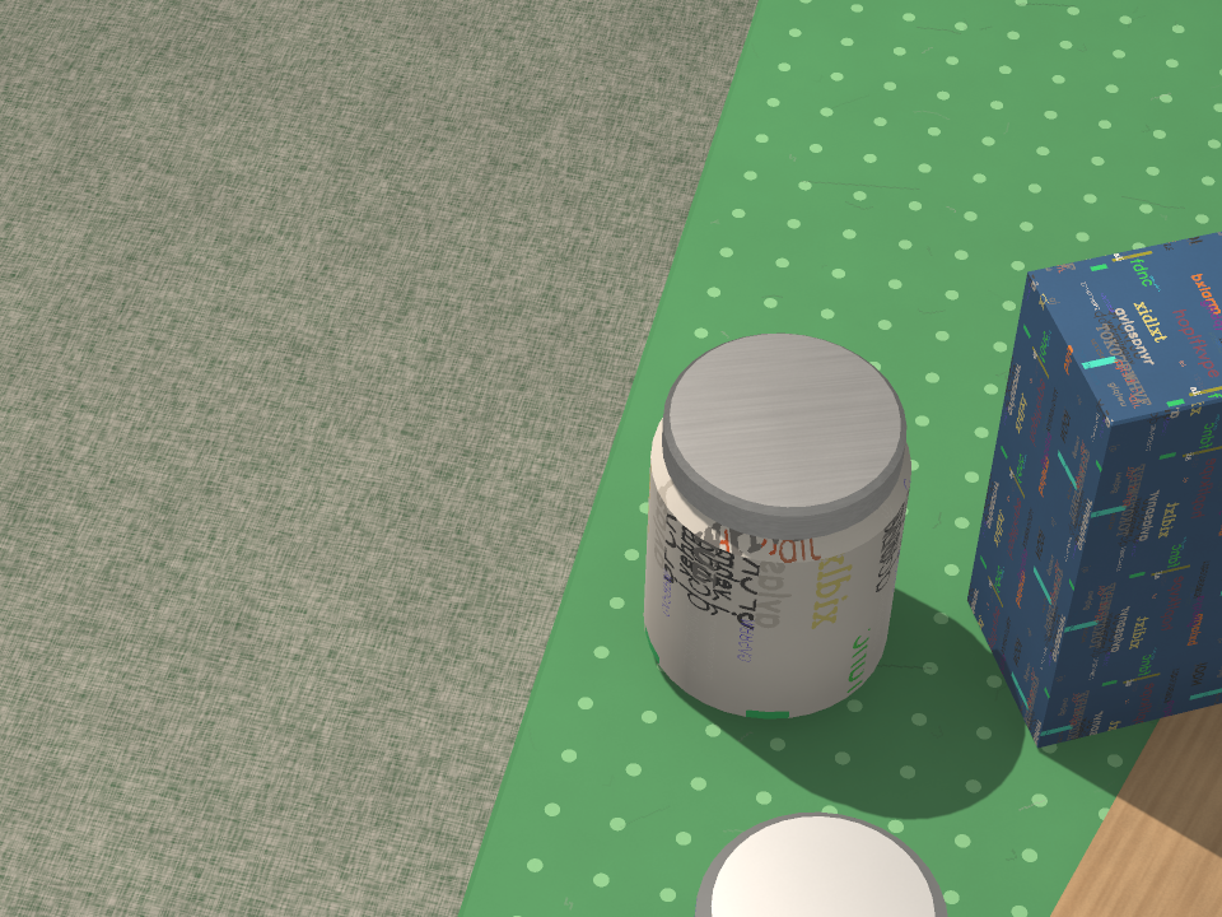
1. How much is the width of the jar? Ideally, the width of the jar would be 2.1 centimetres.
About 7.9 centimetres.
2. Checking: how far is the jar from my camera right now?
Roughly 85 centimetres from the viewpoint.
